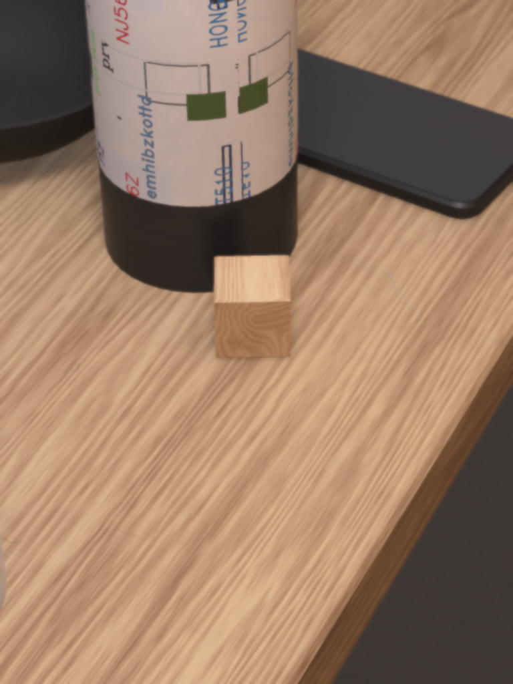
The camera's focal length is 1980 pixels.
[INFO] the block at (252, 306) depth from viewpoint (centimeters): 70.2
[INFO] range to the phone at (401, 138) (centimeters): 81.4
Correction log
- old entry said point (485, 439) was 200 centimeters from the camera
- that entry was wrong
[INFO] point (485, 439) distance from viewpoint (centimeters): 201.1
